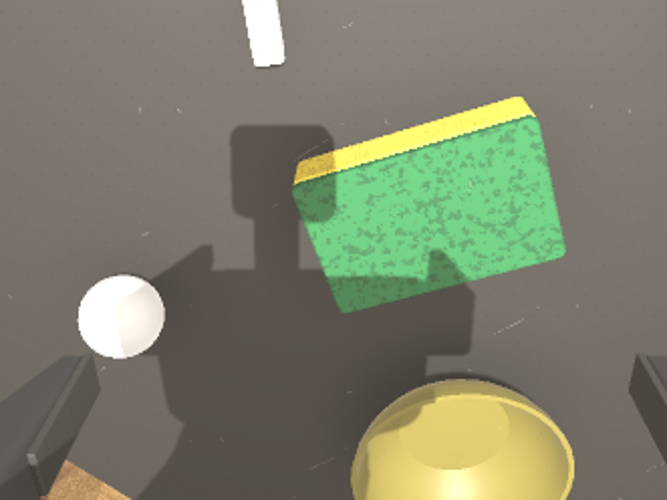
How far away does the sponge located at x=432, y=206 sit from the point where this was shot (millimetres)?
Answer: 310
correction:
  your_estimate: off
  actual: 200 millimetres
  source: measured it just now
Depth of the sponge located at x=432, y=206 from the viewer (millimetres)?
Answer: 200
